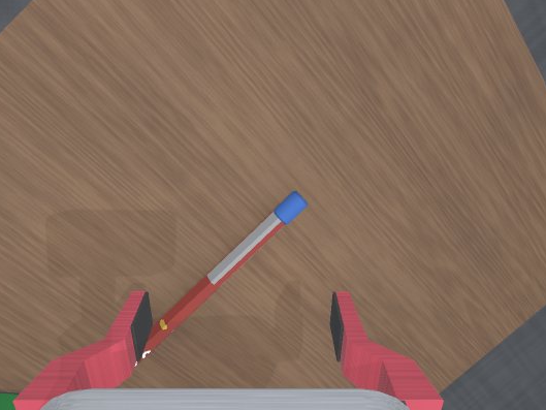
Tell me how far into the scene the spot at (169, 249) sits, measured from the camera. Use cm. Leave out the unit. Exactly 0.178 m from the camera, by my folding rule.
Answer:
17.8
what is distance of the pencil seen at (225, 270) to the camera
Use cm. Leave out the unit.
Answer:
17.8
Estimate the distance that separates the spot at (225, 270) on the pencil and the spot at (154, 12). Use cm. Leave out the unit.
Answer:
10.6
